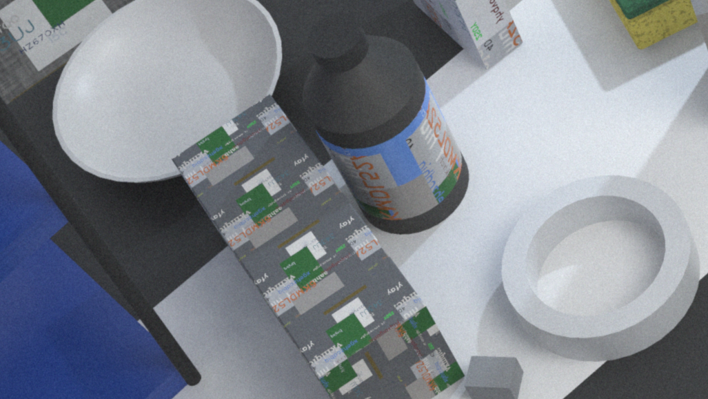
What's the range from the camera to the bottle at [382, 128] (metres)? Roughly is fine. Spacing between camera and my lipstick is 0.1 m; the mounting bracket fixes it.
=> 1.3 m.
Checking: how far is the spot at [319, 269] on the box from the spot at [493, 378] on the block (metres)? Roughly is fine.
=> 0.1 m.
